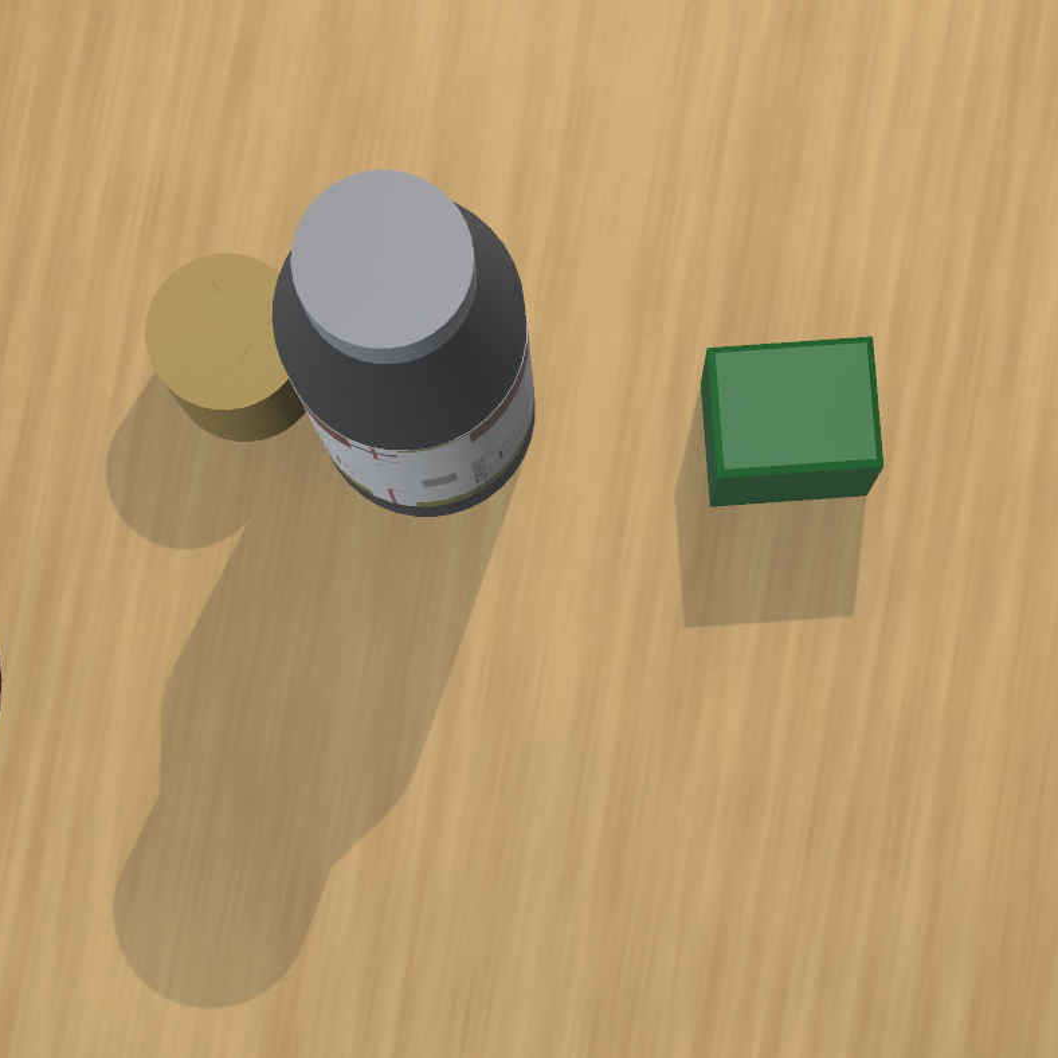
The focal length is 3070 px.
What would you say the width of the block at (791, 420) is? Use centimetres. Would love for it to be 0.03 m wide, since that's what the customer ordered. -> 3.4 cm
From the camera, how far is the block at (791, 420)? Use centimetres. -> 59.9 cm
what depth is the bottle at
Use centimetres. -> 50.1 cm
